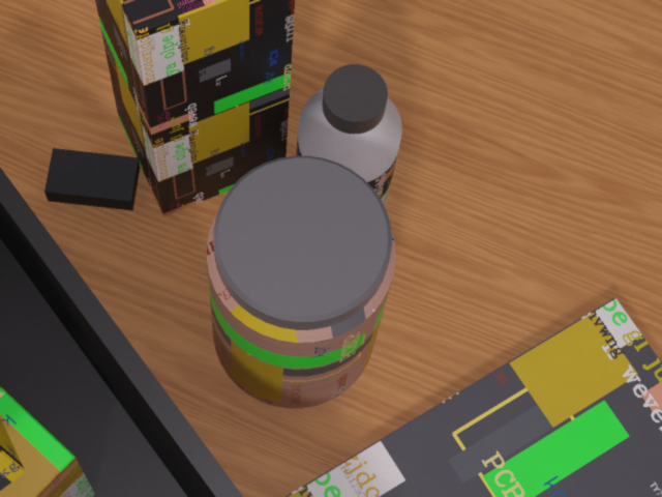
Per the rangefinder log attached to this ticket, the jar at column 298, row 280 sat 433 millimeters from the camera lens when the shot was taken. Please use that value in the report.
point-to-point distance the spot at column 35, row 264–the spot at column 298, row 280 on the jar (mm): 100
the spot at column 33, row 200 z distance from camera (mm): 547
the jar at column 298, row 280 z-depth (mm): 433
